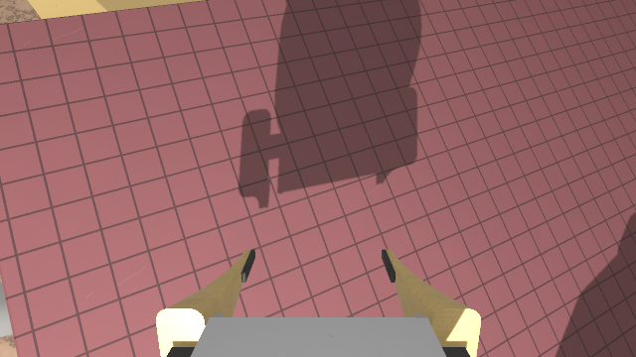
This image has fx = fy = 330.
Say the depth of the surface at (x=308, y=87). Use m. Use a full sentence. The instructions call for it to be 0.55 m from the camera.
Along the camera's viewing axis, the surface at (x=308, y=87) is 0.237 m out.
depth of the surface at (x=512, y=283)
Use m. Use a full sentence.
The range from the camera to the surface at (x=512, y=283) is 0.239 m.
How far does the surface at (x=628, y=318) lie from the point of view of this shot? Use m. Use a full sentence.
In camera coordinates, the surface at (x=628, y=318) has a depth of 0.257 m.
